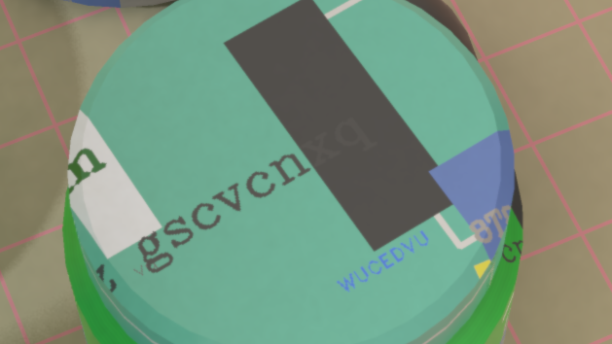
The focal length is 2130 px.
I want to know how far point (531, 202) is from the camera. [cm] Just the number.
43.7
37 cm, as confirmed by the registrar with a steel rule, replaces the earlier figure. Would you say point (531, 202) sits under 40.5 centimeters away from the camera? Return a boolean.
true
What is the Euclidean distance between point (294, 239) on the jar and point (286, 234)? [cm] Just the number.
0.1
